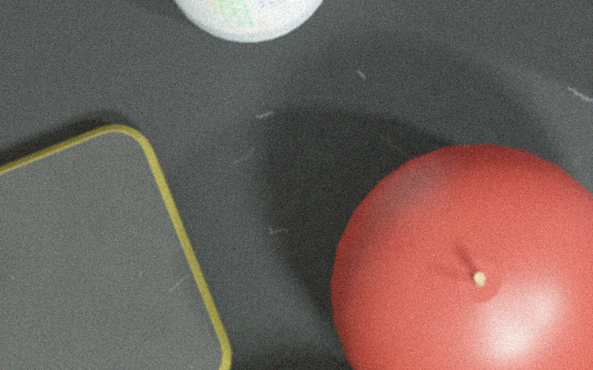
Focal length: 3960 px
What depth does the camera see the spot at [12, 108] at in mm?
about 1045 mm
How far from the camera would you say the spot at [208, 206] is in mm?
about 1040 mm
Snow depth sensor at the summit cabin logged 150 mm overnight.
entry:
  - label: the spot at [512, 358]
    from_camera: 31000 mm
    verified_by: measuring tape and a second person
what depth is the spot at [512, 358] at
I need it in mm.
It looks closer to 969 mm, so I'd double-check that 31000 mm.
